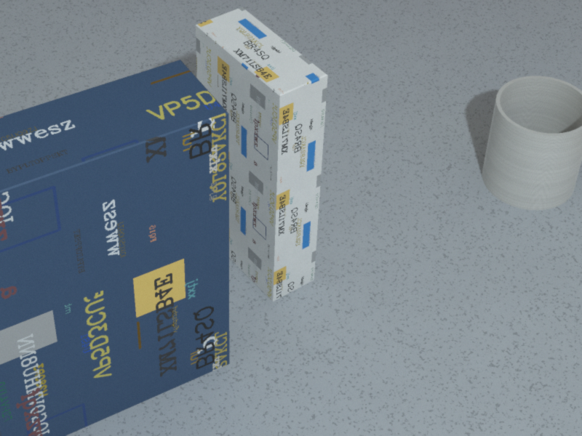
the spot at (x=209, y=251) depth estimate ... 29.7 inches
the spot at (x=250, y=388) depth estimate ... 32.5 inches
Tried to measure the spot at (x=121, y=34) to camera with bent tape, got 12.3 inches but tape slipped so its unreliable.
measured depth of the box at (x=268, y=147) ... 31.2 inches
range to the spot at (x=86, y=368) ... 29.9 inches
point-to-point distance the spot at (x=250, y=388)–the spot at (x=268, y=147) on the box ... 6.5 inches
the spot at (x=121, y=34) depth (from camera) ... 44.2 inches
